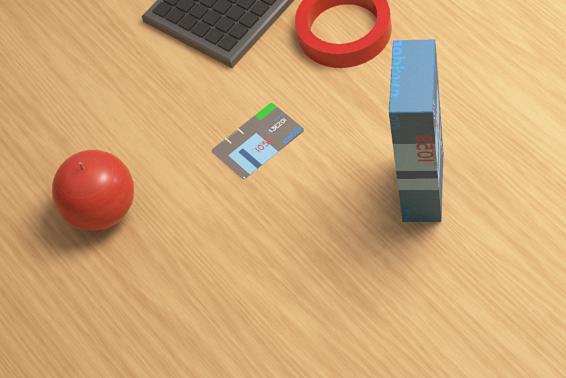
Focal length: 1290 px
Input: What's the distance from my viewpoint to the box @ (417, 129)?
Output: 1140mm
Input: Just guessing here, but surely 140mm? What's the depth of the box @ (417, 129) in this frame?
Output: 1140mm
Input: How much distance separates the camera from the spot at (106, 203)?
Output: 1267mm
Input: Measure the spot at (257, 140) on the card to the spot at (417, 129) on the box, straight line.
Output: 256mm
